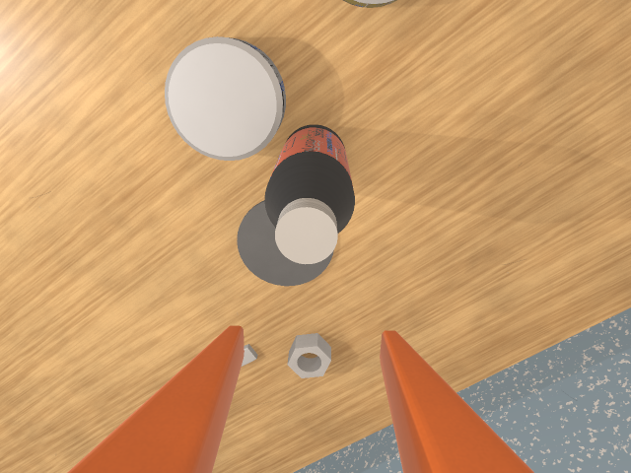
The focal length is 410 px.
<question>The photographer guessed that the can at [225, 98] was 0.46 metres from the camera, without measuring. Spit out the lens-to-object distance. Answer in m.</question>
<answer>0.288 metres</answer>
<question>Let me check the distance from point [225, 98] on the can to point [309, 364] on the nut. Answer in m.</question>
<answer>0.271 metres</answer>
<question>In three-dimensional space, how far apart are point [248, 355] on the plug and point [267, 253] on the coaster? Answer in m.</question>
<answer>0.118 metres</answer>
